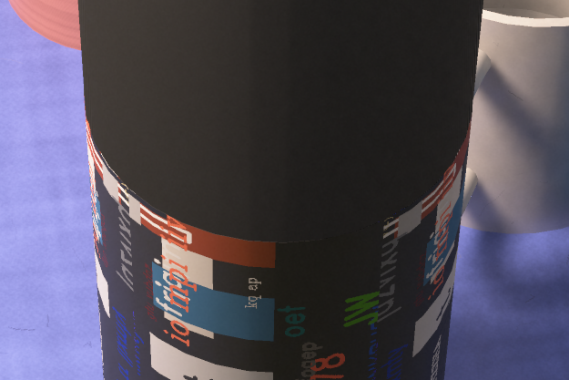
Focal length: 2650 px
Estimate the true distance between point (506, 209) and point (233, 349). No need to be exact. 0.18 metres
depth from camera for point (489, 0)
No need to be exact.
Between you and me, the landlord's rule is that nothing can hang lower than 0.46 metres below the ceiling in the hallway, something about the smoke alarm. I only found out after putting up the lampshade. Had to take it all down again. 0.82 metres
